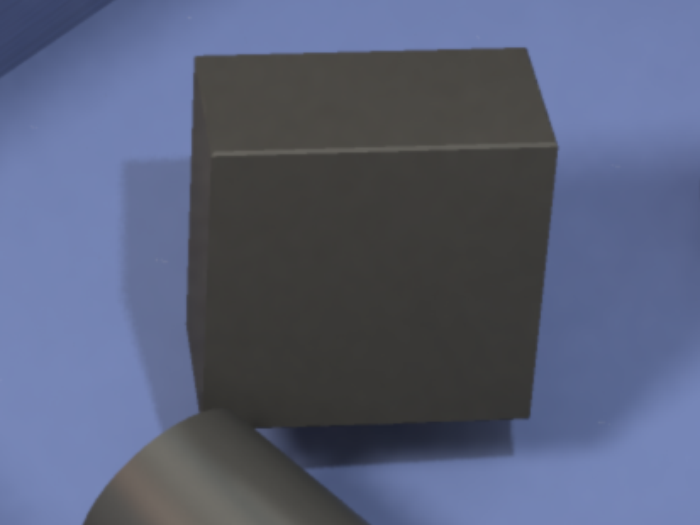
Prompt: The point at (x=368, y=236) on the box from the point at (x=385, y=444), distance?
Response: Around 89 mm.

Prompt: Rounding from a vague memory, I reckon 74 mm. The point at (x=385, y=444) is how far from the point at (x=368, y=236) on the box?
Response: Roughly 89 mm.

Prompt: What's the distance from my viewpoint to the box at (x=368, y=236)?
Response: Maybe 842 mm.

